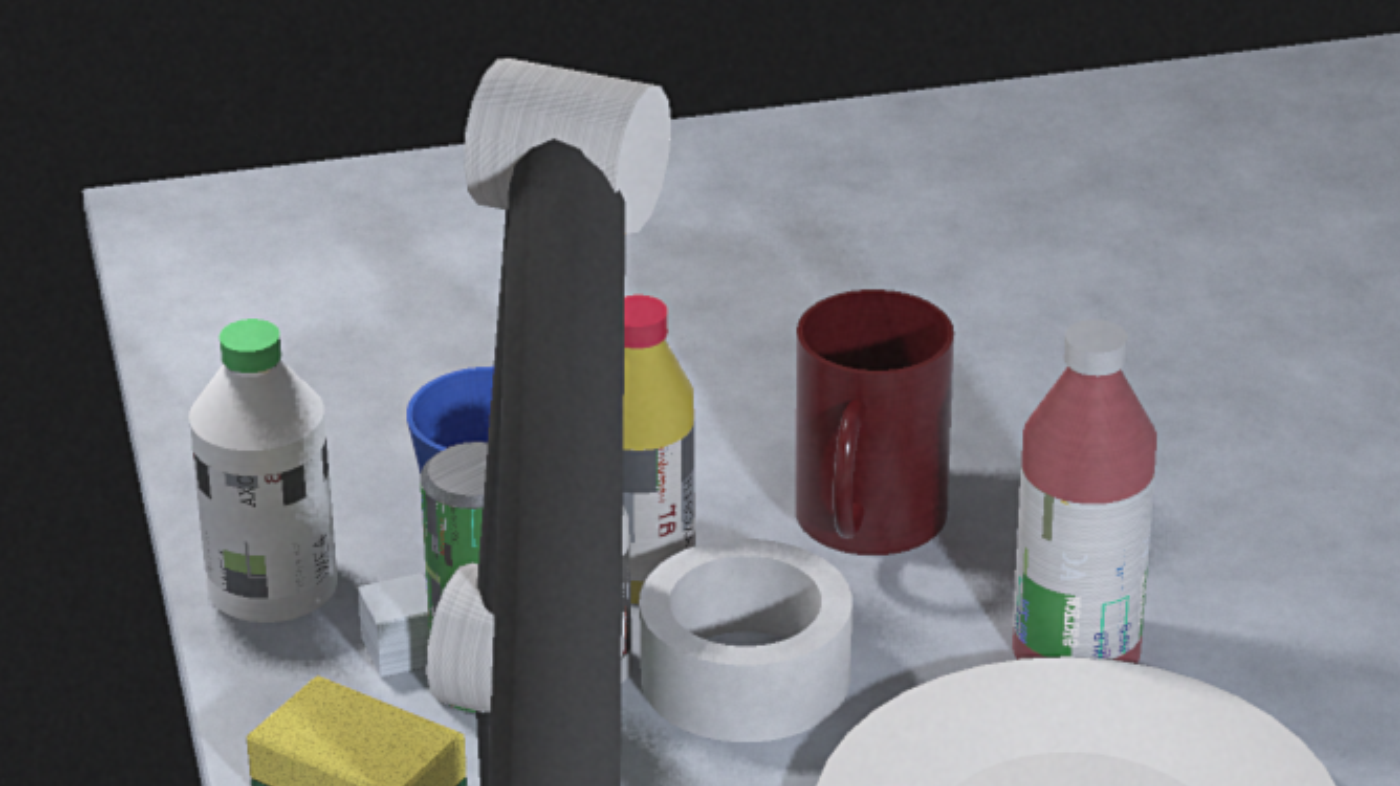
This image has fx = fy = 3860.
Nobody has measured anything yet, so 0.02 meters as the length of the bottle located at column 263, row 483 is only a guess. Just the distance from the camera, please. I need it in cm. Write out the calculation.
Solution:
True size ≈ 16.2 cm
Edge pixels: (247, 319), (275, 621)
Size in pixels = √((275 − 247)² + (621 − 319)²) = 303 px
Depth = focal length × true size / size in pixels = 3860 × 16.2 / 303 = 206.4 cm
